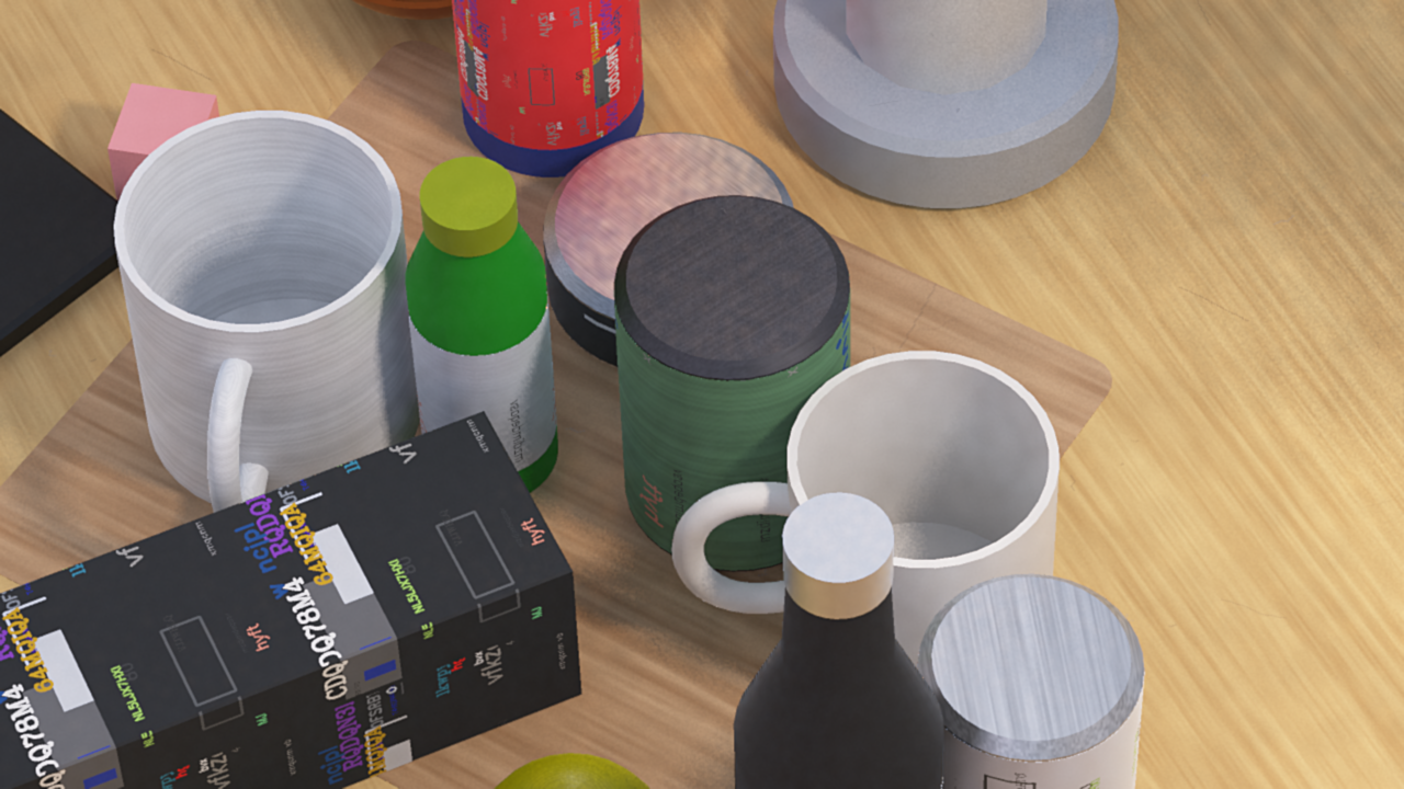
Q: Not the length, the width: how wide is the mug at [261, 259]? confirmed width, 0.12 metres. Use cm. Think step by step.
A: Physical size = 12.0 cm (from the question)
So the width is 12.0 cm.
